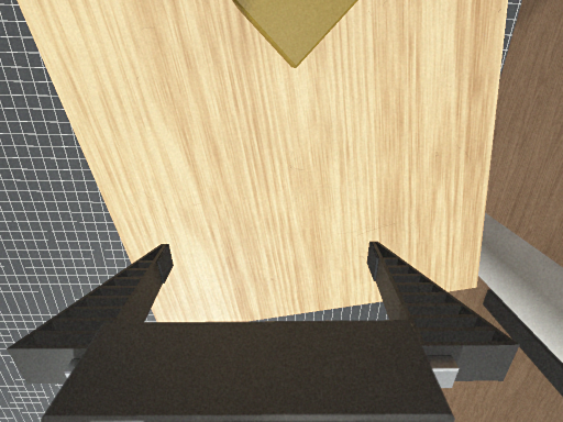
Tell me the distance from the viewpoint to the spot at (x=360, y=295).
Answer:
It's about 34 centimetres away.
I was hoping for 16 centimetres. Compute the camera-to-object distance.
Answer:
Around 34 centimetres.
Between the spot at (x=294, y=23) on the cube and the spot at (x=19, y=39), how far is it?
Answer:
About 20 centimetres.
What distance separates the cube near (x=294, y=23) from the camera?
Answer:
Looks like 18 centimetres.
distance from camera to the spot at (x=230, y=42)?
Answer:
Its depth is about 24 centimetres.
